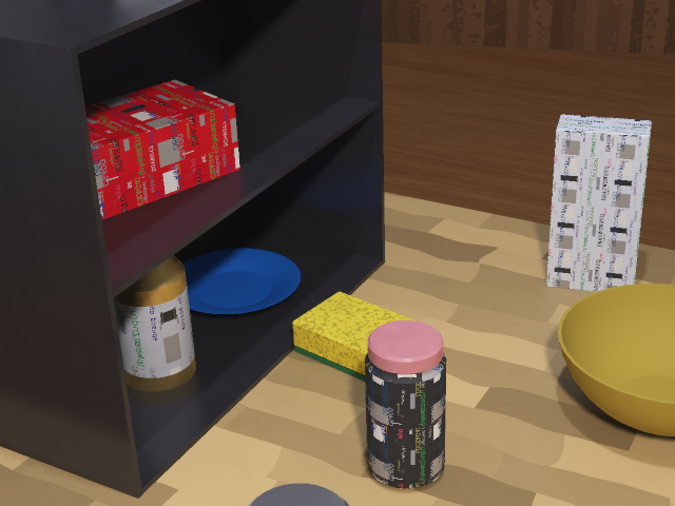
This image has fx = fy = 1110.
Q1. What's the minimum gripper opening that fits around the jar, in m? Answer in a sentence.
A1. The jar has a width of 0.06 metres.

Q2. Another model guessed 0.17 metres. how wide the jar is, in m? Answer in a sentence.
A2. The jar measures 0.06 metres across.

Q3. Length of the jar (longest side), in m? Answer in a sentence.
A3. The overall length of the jar works out to 0.14 metres.

